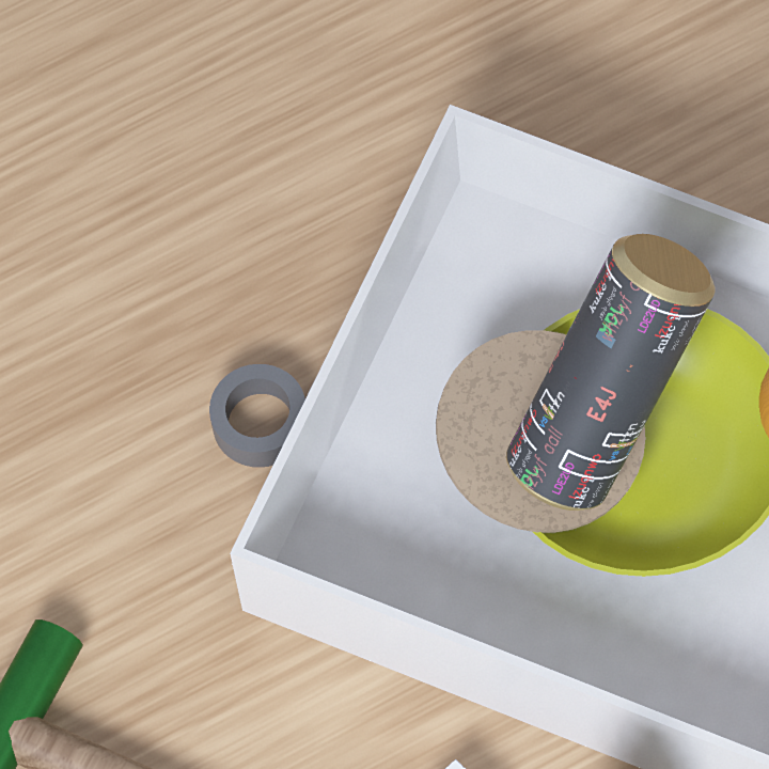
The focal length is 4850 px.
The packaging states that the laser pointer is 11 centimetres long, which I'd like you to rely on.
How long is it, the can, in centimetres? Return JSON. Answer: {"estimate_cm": 14}
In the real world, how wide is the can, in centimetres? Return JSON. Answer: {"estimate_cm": 5}
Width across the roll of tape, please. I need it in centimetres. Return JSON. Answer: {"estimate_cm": 4}
